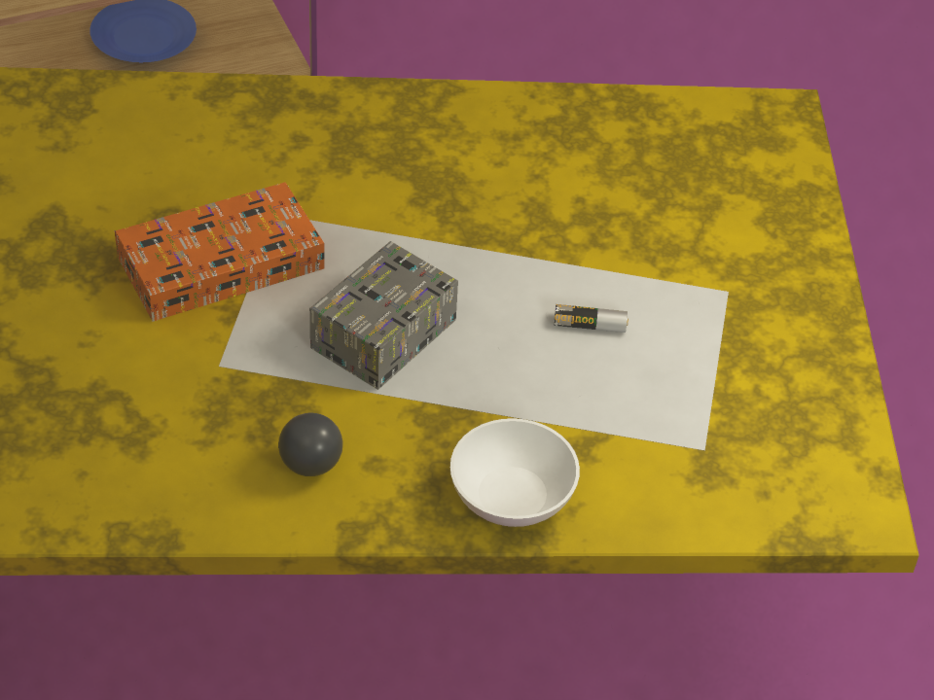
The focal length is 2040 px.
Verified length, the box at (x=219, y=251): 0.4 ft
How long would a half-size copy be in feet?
Going by the figure you gave, it's 0.2 ft.

